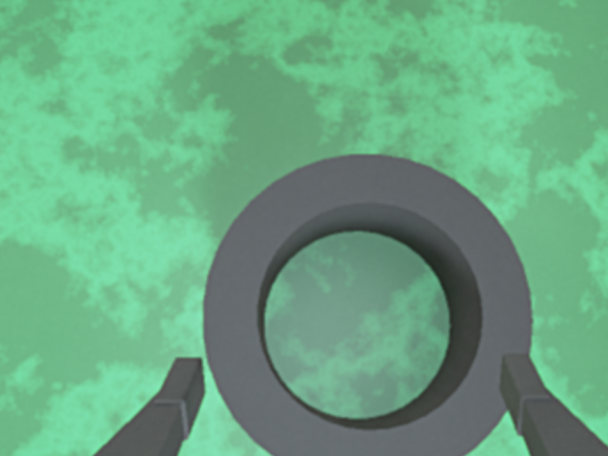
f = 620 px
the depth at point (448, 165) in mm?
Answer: 268 millimetres
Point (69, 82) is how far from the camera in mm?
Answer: 275 millimetres
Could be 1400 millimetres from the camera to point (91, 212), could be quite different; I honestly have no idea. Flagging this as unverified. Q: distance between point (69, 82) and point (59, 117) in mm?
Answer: 16 millimetres
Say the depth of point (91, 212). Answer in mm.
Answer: 263 millimetres
